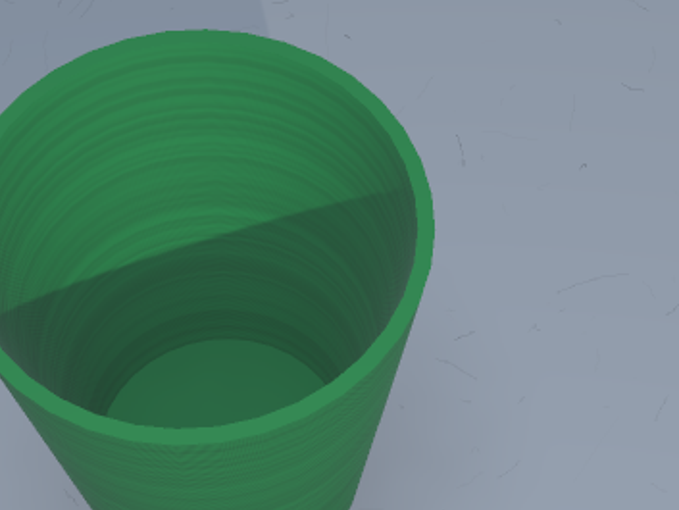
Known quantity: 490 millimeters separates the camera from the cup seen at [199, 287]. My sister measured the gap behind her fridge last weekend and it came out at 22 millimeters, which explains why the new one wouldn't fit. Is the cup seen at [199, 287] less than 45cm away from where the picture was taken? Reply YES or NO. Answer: NO.
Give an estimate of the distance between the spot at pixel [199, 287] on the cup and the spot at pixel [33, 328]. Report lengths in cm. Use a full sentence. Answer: The distance from the spot at pixel [199, 287] on the cup to the spot at pixel [33, 328] is 5.7cm.
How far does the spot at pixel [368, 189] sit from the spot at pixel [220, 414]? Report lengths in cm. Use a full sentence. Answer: As the crow flies, the spot at pixel [220, 414] to the spot at pixel [368, 189] is 9.1cm.
